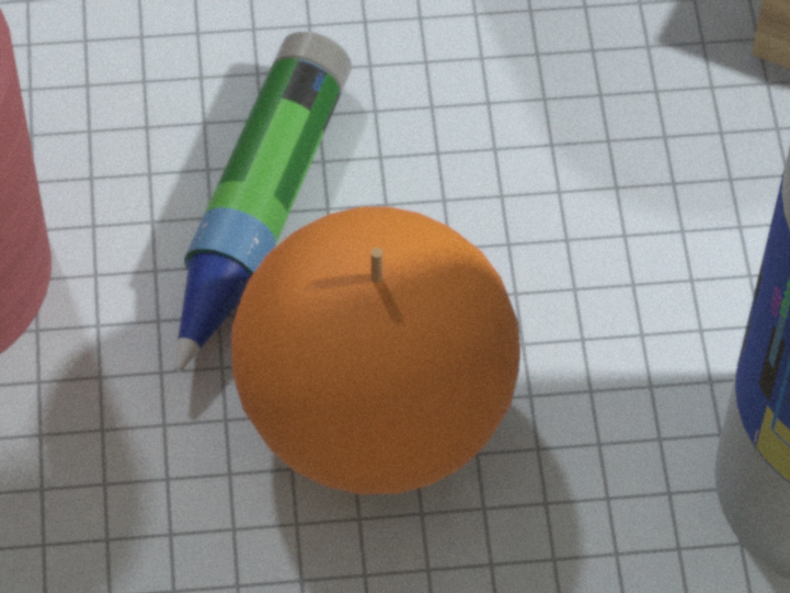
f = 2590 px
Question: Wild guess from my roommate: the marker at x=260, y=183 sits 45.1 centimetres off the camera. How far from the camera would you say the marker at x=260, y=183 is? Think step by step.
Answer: Real size ≈ 1.9 cm
Endpoints: (216, 187), (286, 219)
Apparent size = √((286 - 216)² + (219 - 187)²) = 77 px
Distance from the camera = focal length × real size / apparent size = 2590 × 1.9 / 77 = 63.9 cm
